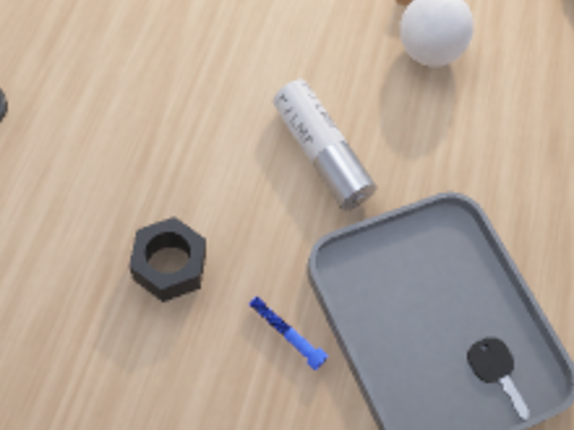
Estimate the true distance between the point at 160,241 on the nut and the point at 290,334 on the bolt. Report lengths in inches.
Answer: 3 inches
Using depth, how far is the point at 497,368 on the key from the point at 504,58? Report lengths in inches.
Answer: 7.4 inches
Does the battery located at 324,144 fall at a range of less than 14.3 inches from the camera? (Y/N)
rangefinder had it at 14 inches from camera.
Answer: Y
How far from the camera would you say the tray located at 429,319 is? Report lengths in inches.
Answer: 13.3 inches
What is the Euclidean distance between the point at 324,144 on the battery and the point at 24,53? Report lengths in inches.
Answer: 6.5 inches
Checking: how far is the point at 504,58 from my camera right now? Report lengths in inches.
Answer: 16.4 inches
